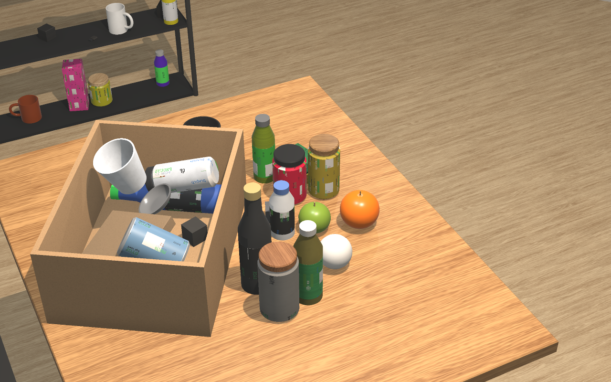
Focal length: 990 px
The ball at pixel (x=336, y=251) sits 185 cm from the camera.
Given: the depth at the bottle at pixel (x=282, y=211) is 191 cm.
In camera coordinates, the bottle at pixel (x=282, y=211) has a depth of 191 cm.
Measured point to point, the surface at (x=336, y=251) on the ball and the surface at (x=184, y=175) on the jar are 33 cm apart.
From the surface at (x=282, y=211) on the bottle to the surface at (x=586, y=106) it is 205 cm.
